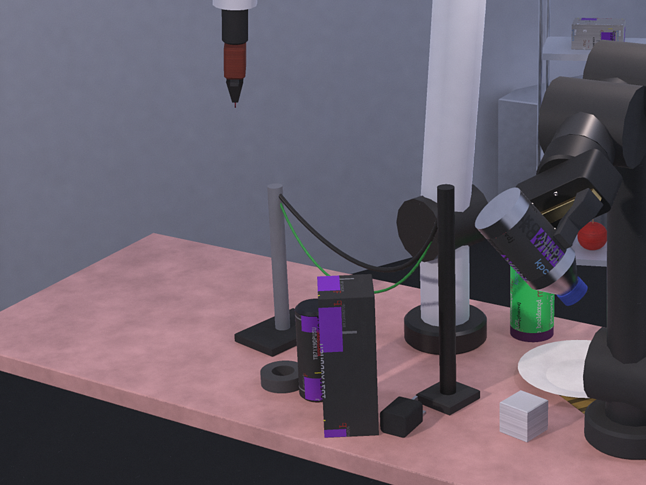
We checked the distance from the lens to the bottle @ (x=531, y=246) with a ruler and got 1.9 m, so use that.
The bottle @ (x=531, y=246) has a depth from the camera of 1.9 m.
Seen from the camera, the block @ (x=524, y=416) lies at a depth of 2.39 m.
